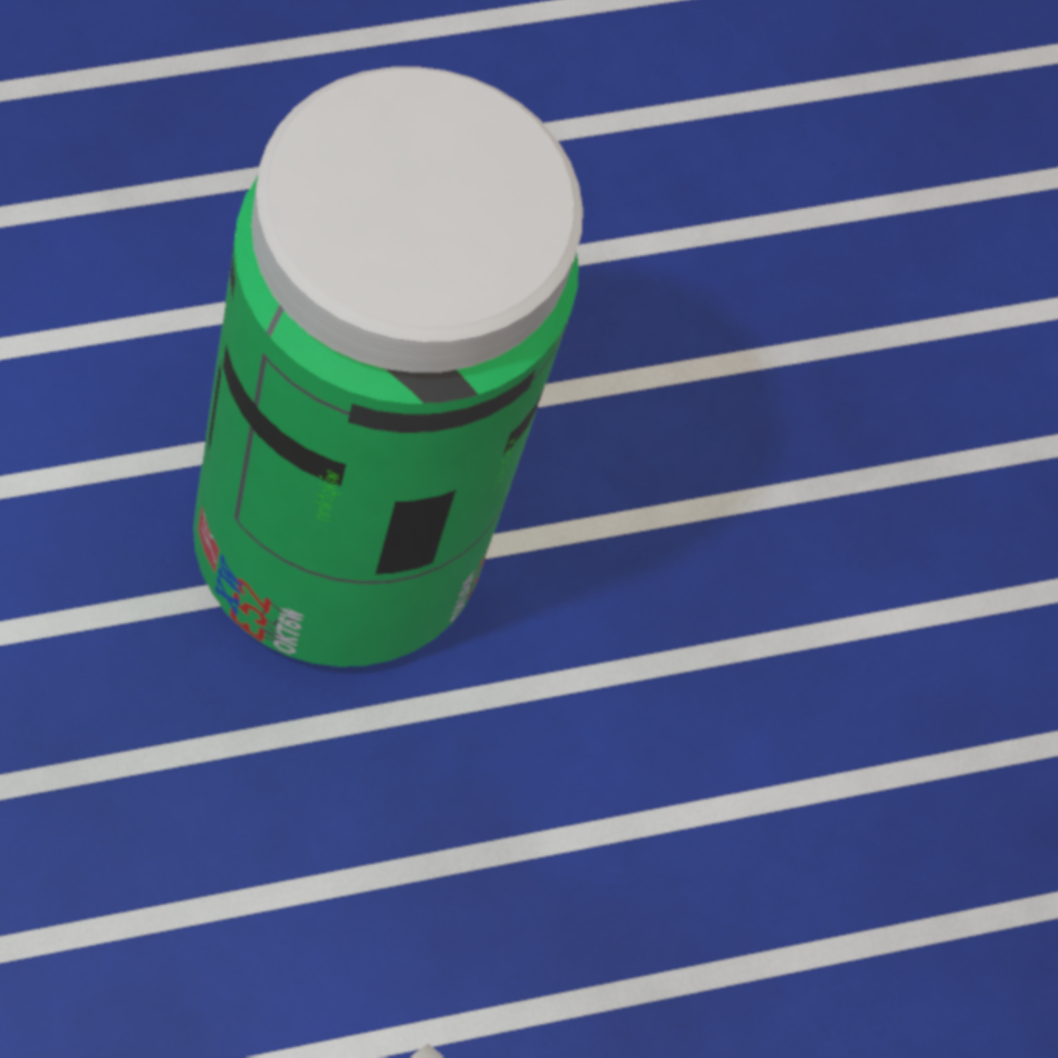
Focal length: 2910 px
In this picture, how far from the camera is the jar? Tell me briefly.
It's about 20.9 inches away.
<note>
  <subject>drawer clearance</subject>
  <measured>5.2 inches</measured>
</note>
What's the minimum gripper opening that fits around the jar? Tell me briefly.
About 2.5 inches.
